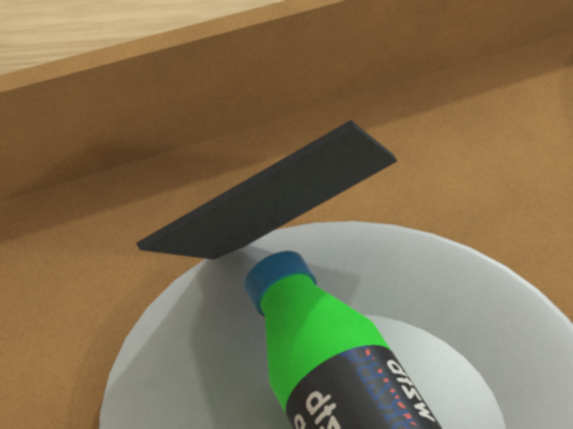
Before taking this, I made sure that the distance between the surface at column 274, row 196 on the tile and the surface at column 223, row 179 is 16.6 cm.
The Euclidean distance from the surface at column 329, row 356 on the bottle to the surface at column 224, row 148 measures 25.6 cm.
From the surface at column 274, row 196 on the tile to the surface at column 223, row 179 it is 16.6 cm.
